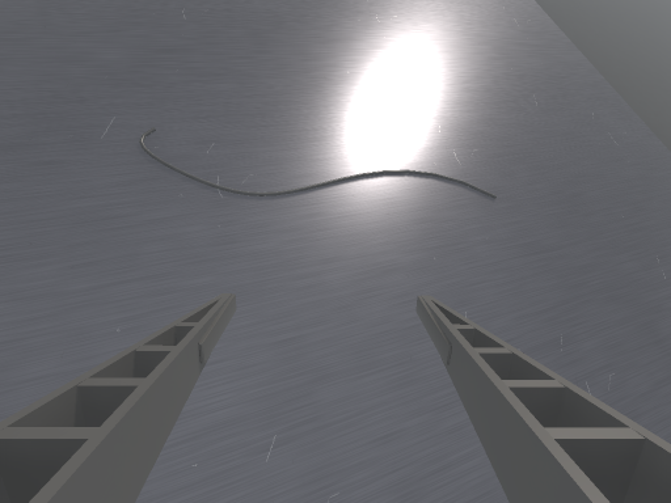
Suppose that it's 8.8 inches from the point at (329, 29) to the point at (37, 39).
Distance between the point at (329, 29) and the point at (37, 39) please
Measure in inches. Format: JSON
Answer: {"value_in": 8.8}
